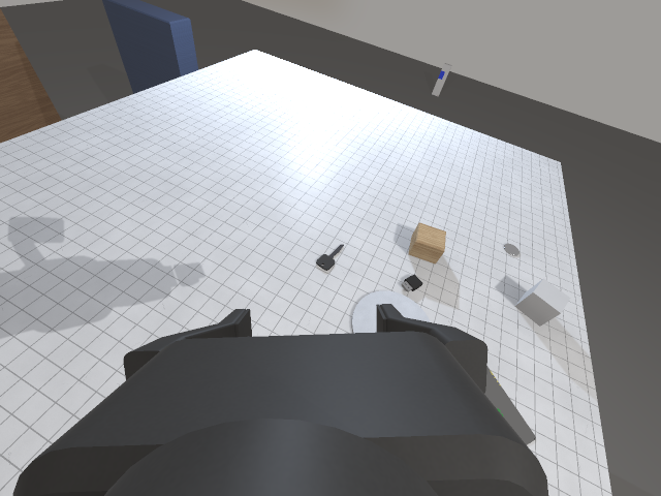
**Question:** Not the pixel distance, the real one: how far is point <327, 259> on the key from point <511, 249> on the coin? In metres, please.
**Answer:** 0.321 m.

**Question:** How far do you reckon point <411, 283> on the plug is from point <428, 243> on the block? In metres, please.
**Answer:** 0.067 m.

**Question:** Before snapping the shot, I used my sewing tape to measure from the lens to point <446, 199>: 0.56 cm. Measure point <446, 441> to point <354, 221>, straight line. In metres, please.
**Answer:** 0.441 m.

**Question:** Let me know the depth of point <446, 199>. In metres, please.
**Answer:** I think there's been a mix-up: it looks like 0.56 m, not 0.56 cm.

